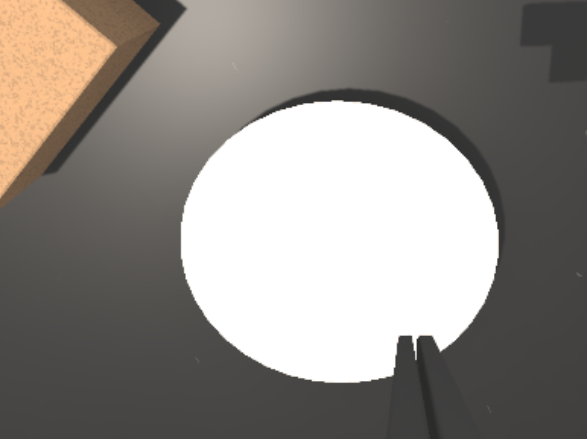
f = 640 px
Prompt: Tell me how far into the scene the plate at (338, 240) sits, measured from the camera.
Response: approx. 301 millimeters

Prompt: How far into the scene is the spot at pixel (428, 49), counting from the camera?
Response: approx. 263 millimeters

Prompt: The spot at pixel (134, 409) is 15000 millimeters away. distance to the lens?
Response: It looks closer to 362 millimeters, so I'd double-check that 15000 millimeters.

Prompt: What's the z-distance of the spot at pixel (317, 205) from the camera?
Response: approx. 295 millimeters

